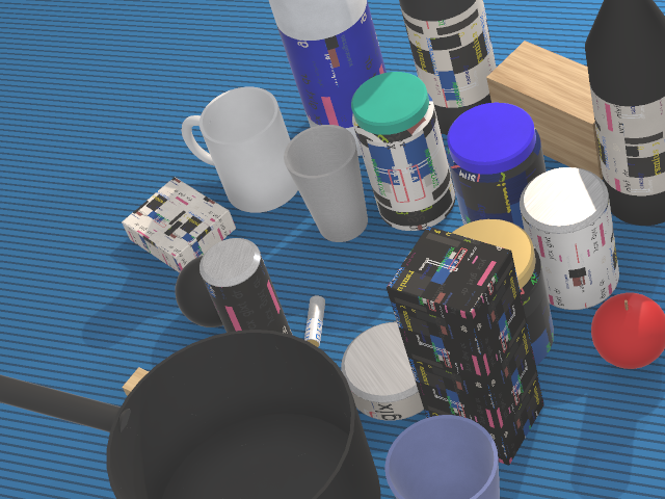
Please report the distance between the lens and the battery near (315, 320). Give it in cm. 139 centimetres
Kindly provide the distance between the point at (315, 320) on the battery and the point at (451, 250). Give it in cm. 26.1 centimetres
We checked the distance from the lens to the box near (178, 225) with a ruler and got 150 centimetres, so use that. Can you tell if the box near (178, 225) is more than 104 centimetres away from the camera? yes
